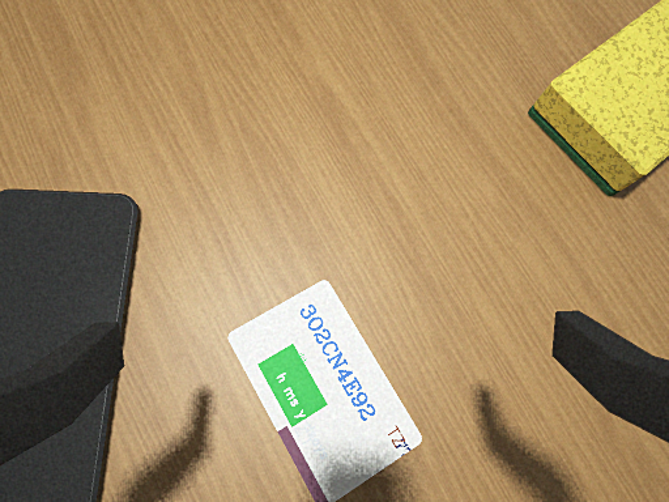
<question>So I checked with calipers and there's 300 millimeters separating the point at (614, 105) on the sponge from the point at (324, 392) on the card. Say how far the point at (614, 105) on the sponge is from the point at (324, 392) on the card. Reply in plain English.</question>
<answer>I get 300 millimeters.</answer>
